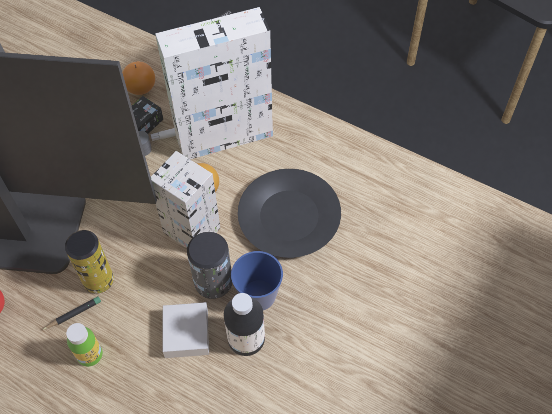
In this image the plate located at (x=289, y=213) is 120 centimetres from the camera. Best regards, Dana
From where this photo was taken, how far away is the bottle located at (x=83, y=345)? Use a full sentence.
The distance between the lens and the bottle located at (x=83, y=345) is 103 centimetres.

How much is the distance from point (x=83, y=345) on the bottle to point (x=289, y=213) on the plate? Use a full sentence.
Point (x=83, y=345) on the bottle and point (x=289, y=213) on the plate are 37 centimetres apart.

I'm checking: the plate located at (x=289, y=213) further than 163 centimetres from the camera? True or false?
false

